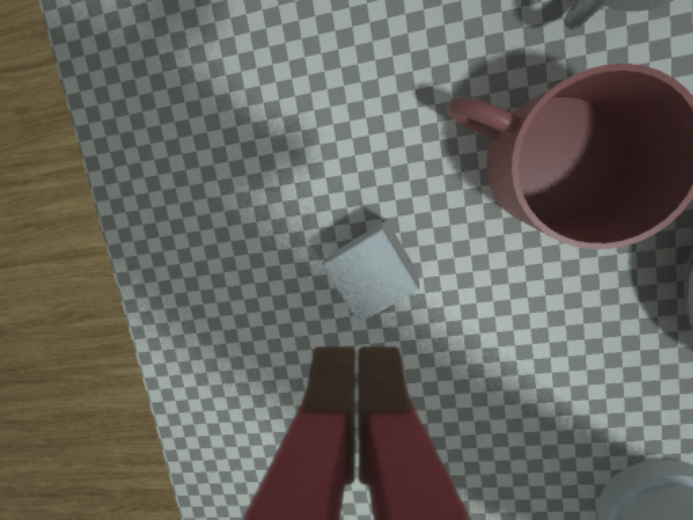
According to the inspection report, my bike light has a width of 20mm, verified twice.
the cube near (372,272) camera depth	272mm
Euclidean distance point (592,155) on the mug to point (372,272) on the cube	160mm
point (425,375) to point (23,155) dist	1607mm
